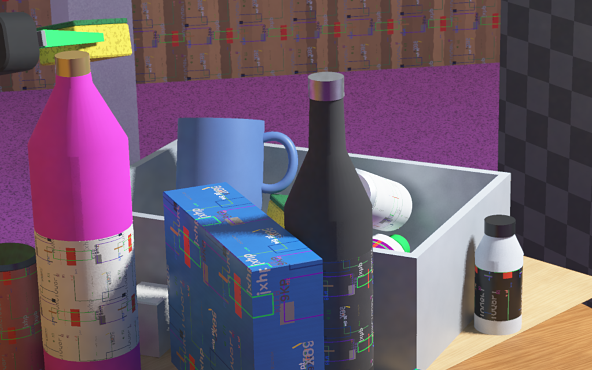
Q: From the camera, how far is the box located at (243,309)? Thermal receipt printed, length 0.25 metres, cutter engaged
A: I'd estimate 1.35 metres.
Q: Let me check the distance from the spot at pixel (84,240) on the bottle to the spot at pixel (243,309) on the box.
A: About 0.18 metres apart.
